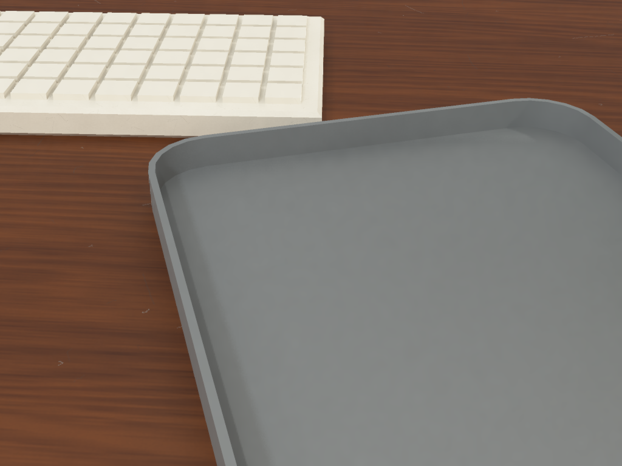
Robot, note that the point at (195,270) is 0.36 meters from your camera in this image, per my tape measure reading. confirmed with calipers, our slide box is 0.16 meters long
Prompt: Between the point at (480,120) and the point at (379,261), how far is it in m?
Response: It comes to 0.143 meters.

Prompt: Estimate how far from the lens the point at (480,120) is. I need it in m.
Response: 0.471 meters from the camera.

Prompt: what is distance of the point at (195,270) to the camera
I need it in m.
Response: That's given as 0.36 meters.

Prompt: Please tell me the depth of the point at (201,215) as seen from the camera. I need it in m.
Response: 0.398 meters.

